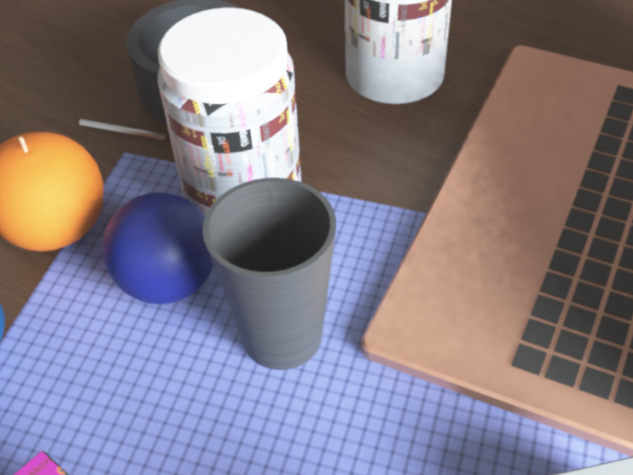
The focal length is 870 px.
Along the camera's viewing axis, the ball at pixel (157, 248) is 486 millimetres out.
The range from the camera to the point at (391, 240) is 560 millimetres.
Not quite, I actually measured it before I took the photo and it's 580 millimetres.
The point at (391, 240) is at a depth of 580 millimetres.
